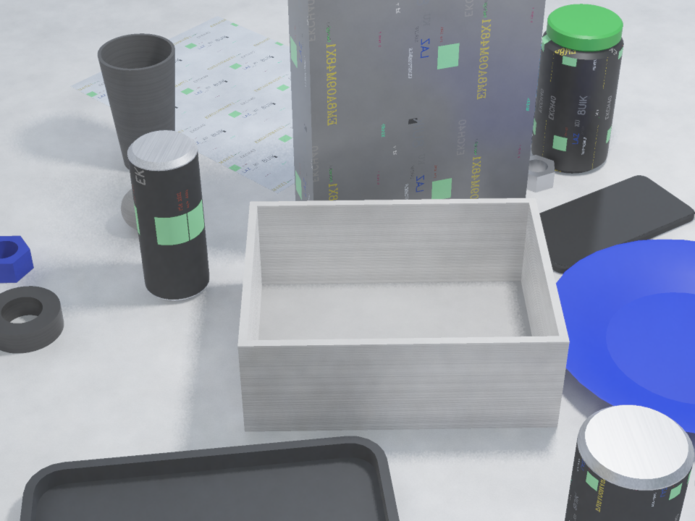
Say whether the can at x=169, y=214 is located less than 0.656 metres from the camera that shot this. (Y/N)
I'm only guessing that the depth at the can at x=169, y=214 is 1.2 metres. N
